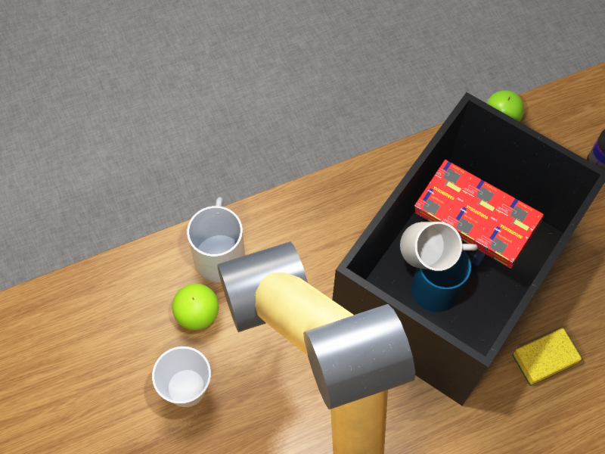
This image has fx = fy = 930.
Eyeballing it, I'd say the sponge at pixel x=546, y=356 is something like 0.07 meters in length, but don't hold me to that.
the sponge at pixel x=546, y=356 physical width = 0.06 meters
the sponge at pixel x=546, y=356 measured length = 0.1 meters
